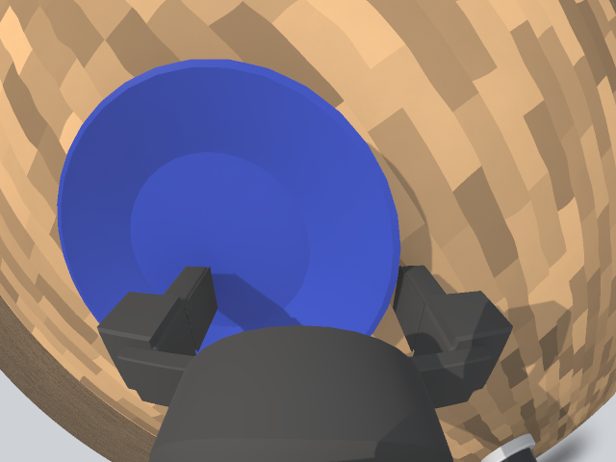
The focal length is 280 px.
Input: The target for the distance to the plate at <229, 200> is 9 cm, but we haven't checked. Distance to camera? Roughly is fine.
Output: 11 cm
